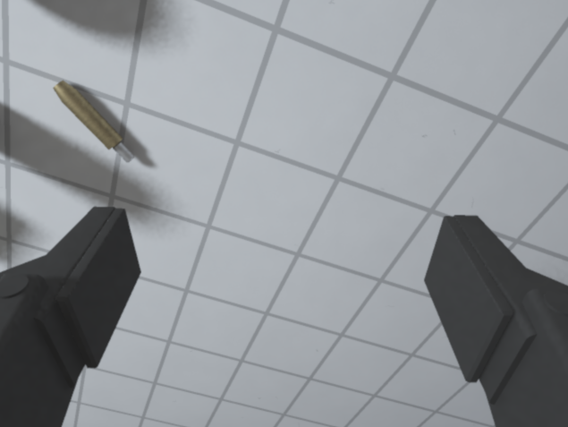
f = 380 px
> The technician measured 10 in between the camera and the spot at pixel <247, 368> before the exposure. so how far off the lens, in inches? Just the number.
10
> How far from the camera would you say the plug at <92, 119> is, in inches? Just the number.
5.9
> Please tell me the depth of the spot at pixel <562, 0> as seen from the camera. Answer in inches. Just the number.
5.2
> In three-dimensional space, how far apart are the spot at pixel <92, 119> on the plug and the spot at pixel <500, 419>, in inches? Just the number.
6.3
